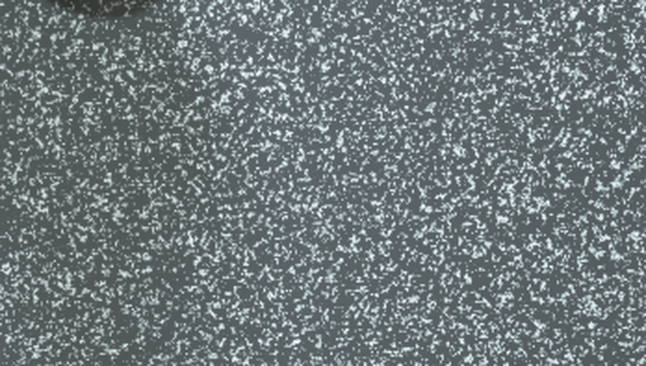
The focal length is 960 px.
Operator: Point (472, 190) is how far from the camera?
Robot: 34.6 centimetres
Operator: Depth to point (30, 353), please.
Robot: 32.6 centimetres
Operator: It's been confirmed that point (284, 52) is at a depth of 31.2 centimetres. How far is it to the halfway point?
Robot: 15.6 centimetres
